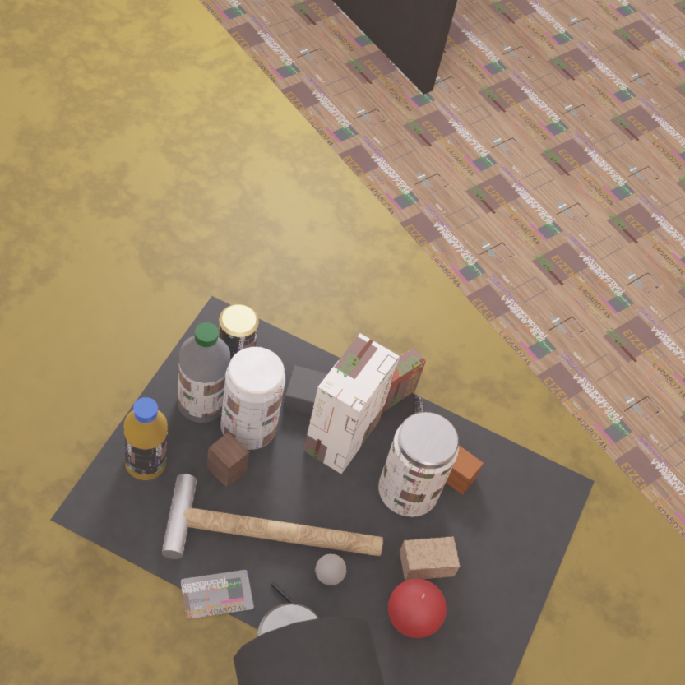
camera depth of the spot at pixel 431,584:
1.47 m.
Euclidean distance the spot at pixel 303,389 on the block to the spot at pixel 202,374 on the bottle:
0.17 m.
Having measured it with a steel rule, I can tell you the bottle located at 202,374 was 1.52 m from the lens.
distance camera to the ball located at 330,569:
1.48 m.
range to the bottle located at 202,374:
1.52 m.
